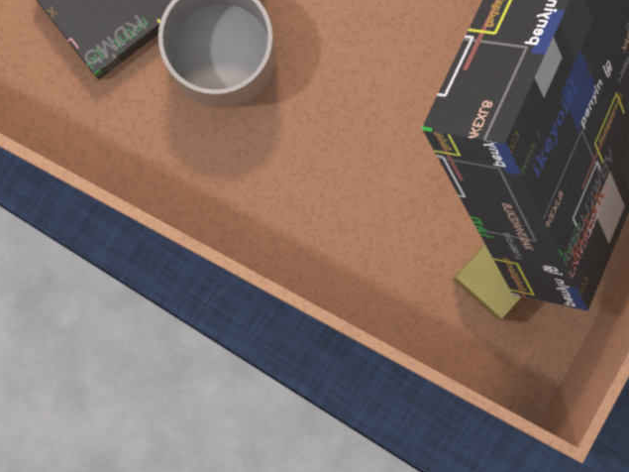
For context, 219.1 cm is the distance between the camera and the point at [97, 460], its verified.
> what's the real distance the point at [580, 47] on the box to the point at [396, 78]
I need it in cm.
28.1
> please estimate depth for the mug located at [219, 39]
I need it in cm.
135.2
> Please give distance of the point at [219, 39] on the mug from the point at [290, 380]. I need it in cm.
25.9
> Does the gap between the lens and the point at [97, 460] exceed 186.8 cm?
yes
